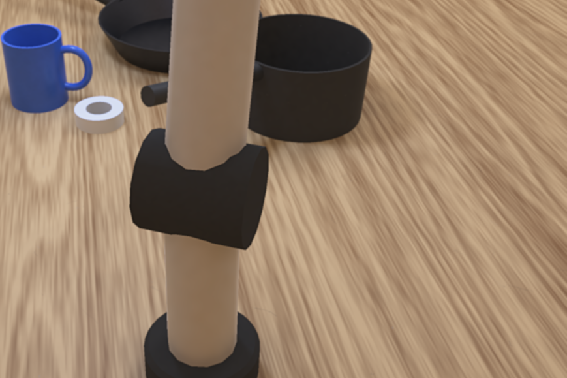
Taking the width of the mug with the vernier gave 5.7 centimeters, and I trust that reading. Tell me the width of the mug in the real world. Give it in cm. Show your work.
Physical size = 5.7 cm (given)
No estimate is needed, so the answer is 5.7 cm.
